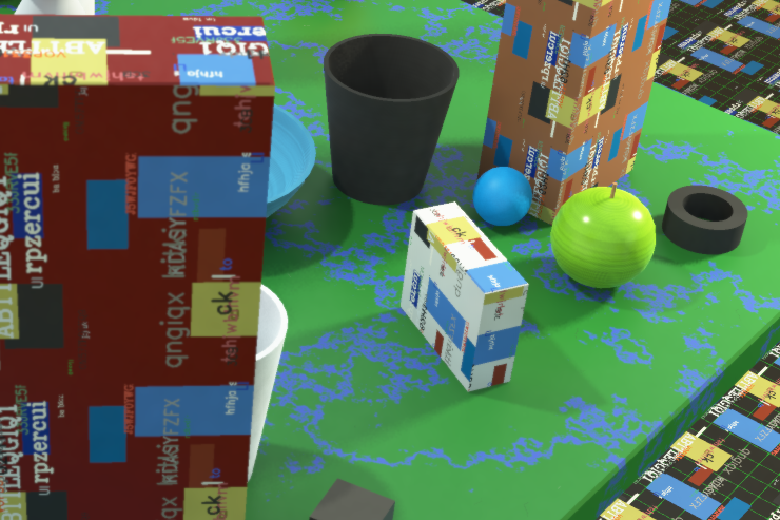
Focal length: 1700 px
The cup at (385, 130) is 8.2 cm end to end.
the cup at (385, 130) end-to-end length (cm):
8.2
